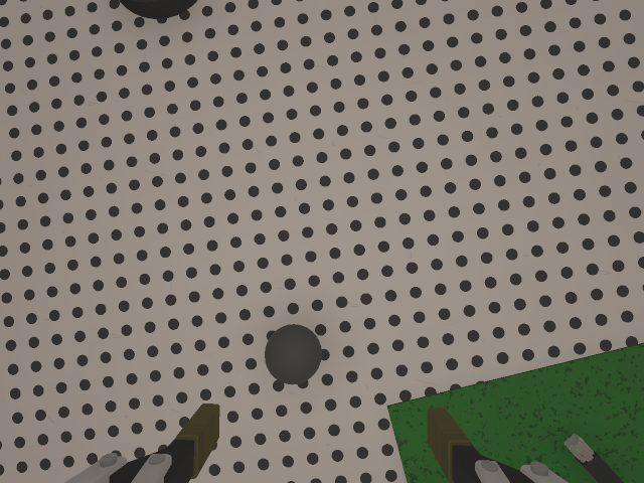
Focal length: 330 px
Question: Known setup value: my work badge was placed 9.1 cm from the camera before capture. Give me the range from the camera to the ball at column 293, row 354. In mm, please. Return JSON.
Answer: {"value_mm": 226}

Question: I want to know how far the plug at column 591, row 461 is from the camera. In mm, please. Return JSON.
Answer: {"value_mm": 243}

